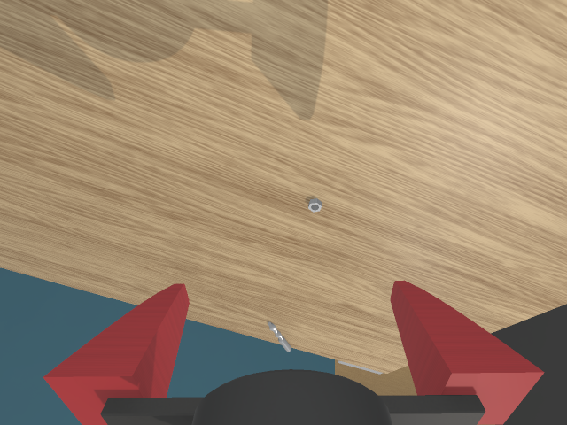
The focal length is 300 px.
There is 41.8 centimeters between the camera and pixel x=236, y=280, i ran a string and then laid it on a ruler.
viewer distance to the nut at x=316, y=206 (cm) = 29.3
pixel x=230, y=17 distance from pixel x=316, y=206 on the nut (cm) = 17.1
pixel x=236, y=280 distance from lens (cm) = 41.8
